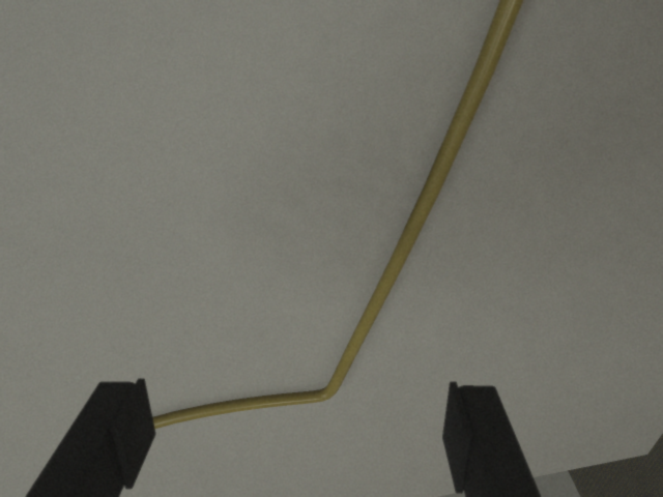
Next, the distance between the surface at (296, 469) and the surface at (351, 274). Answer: roughly 18.3cm
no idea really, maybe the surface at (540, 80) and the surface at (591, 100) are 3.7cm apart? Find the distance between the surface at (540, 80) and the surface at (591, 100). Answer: roughly 2.3cm
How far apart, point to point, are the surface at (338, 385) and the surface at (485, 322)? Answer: roughly 8.1cm
